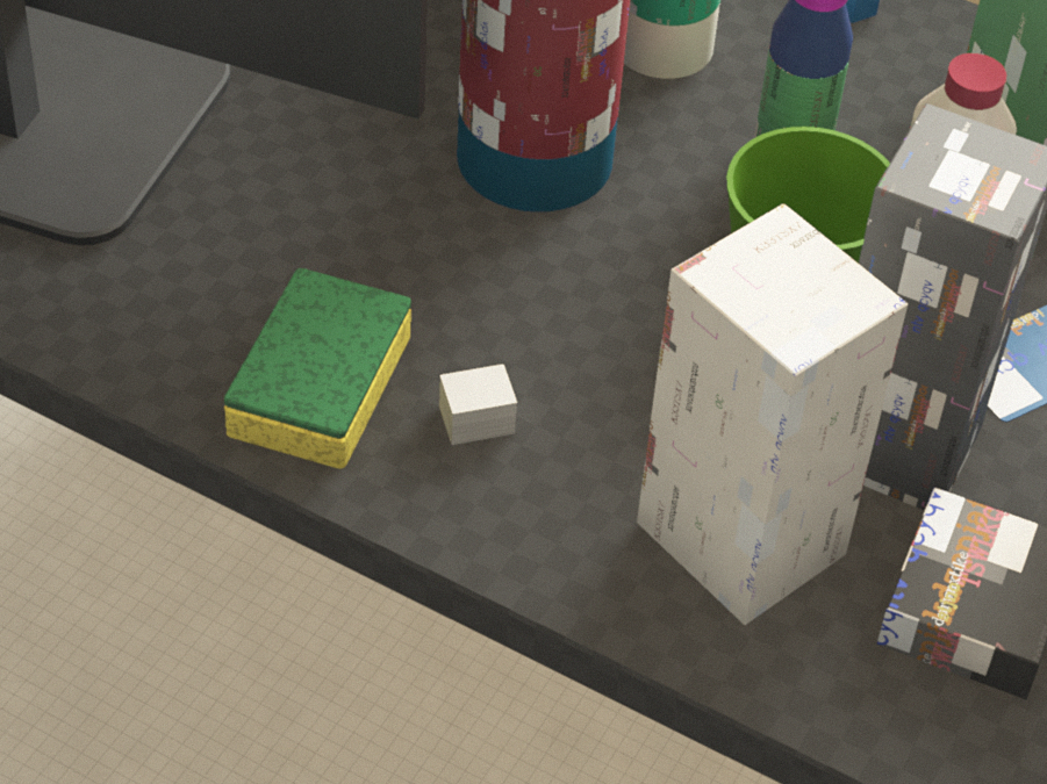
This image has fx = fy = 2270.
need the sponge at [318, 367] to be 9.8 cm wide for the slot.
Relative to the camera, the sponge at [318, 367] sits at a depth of 112 cm.
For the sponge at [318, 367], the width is 6.8 cm.
